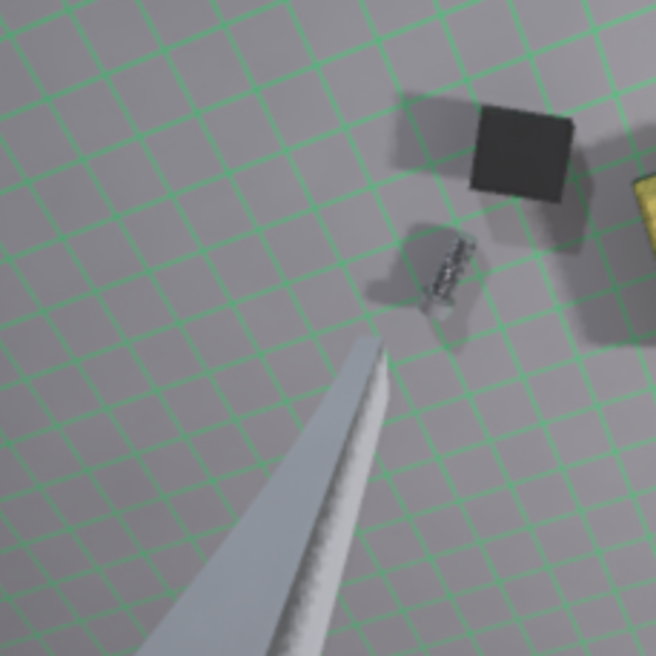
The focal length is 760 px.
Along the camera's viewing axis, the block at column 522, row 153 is 0.321 m out.
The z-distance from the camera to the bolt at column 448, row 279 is 0.366 m.
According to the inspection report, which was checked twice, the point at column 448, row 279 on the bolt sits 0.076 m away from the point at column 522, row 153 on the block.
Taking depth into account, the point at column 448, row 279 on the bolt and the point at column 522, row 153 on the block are 0.076 m apart.
